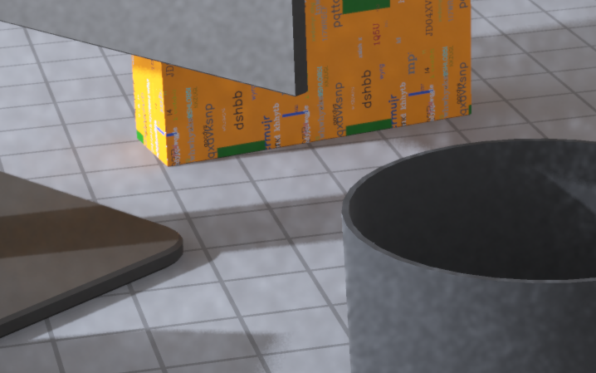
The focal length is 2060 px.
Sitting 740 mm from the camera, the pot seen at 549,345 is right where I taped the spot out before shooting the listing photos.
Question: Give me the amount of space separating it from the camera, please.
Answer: 740 mm

